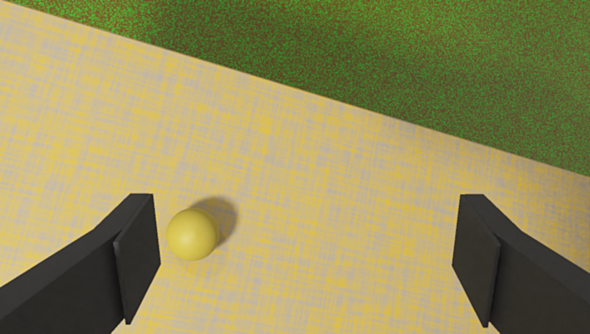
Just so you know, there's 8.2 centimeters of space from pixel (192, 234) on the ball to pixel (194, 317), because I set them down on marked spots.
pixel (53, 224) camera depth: 41.6 centimeters
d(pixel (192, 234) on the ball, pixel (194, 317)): 8.2 centimeters
